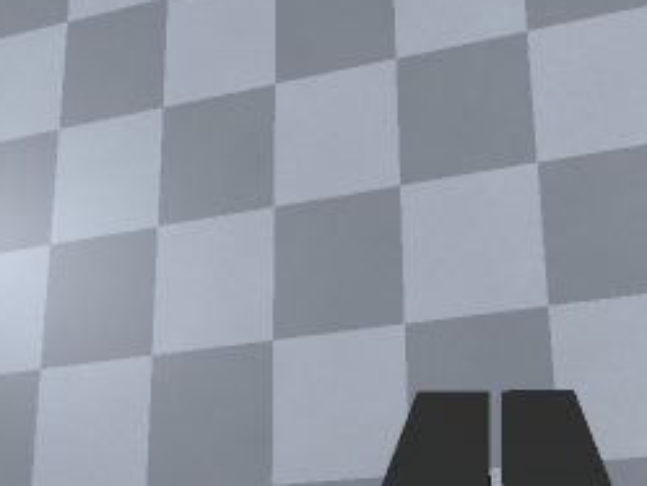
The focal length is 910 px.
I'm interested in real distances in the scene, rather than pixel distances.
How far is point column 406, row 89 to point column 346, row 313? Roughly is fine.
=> About 4 centimeters.
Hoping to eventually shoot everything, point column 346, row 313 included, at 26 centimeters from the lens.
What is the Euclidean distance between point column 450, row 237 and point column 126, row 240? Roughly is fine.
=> About 6 centimeters.
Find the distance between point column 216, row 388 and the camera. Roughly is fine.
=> About 14 centimeters.
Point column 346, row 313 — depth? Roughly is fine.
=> About 14 centimeters.
